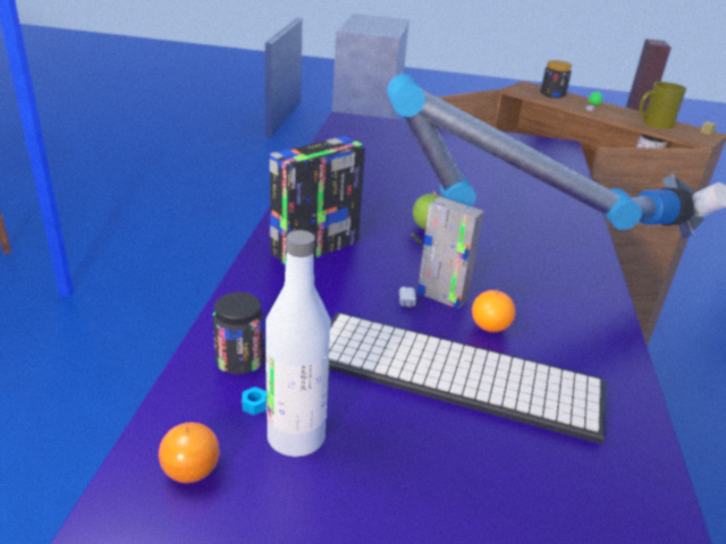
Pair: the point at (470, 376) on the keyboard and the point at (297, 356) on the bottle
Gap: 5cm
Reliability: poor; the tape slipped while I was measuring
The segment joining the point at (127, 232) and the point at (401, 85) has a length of 206cm.
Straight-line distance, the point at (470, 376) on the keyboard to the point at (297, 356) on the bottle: 32cm.
